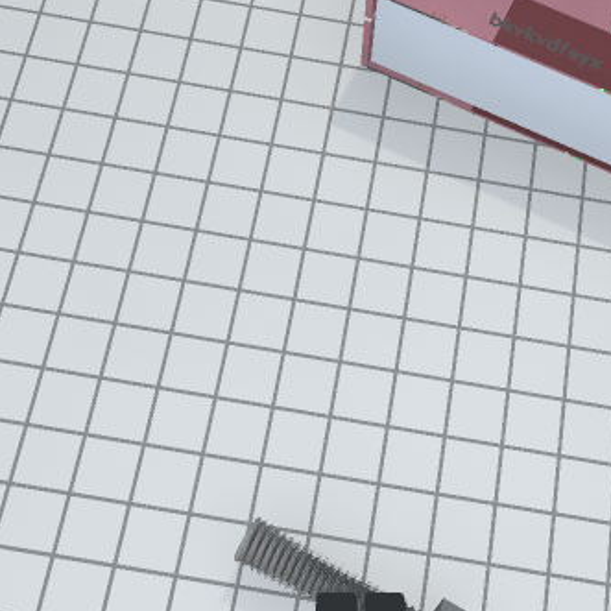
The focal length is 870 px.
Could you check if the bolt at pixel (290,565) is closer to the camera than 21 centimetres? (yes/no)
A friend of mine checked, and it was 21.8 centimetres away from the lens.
No
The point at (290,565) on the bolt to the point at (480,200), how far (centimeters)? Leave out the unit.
12.6
